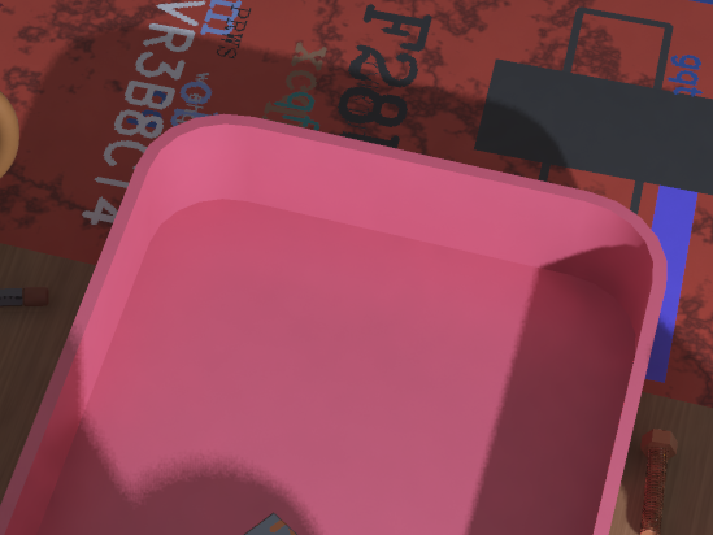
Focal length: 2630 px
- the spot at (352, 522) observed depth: 104.2 cm
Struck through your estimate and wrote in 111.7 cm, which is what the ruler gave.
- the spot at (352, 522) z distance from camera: 111.7 cm
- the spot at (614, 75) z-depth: 129.3 cm
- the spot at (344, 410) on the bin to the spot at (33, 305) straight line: 15 cm
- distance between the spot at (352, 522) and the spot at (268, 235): 16.1 cm
